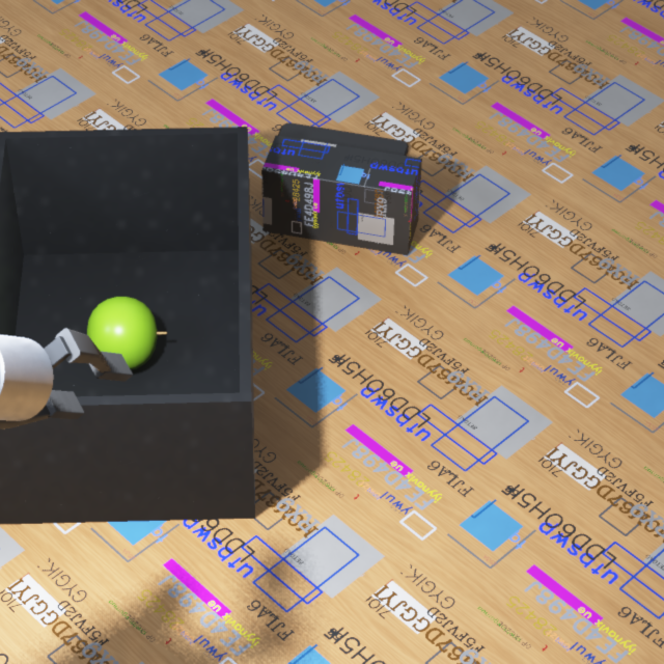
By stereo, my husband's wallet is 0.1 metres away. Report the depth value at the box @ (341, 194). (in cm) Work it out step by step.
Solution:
True span ≈ 10.7 cm
Edge pixels: (332, 242), (347, 147)
Apparent span = √((347 − 332)² + (242 − 147)²) = 96 px
Focal length ≈ 1840 px
Depth = focal length × true span / apparent span = 1840 × 10.7 / 96 = 205.1 cm
